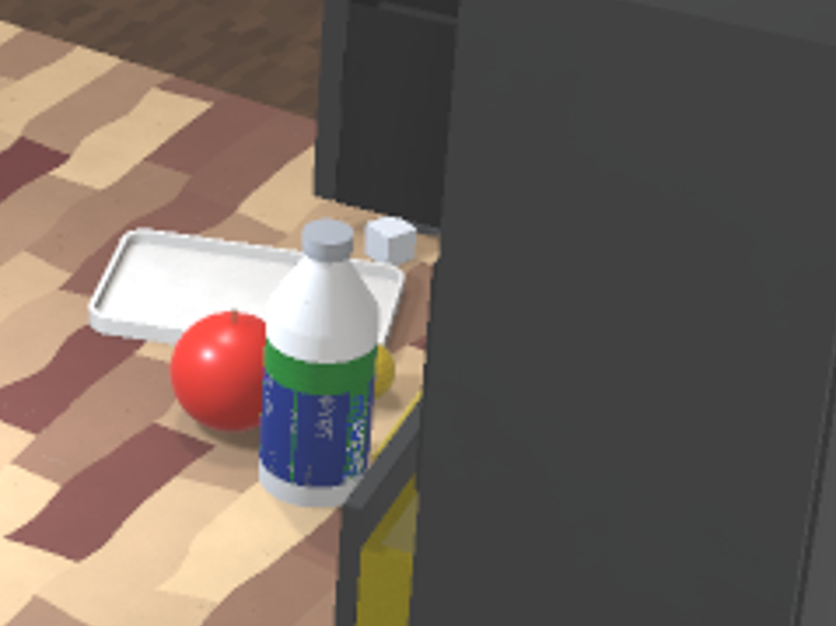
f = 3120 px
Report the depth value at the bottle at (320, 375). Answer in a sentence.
The bottle at (320, 375) has a depth from the camera of 1.87 m.
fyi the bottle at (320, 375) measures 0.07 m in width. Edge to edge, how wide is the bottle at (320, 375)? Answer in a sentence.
The width of the bottle at (320, 375) is 0.07 m.
